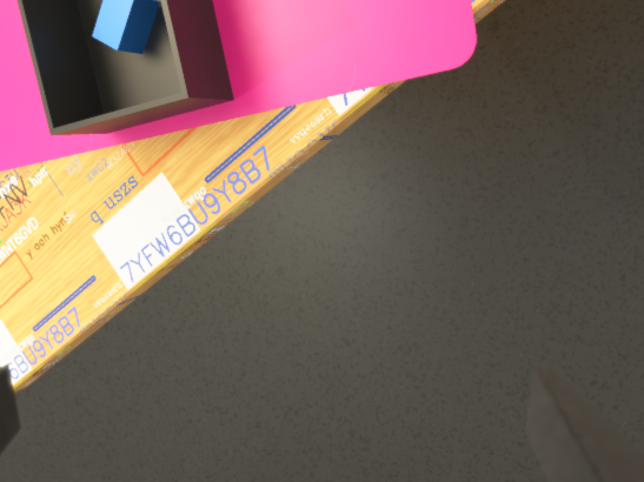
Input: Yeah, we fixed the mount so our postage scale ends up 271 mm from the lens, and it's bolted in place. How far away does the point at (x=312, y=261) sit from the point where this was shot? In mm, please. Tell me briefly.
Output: About 1198 mm.
